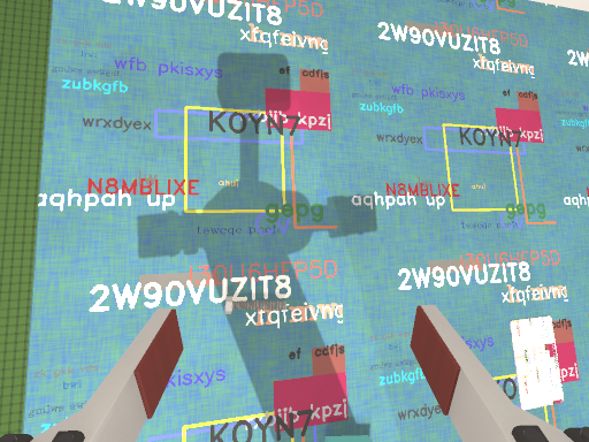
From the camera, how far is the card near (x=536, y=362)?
Somewhere near 0.29 m.

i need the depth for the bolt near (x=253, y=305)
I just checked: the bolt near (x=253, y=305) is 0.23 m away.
The stated value is 0.23 m.

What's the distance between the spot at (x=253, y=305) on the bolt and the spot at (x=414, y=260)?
Straight line: 0.16 m.

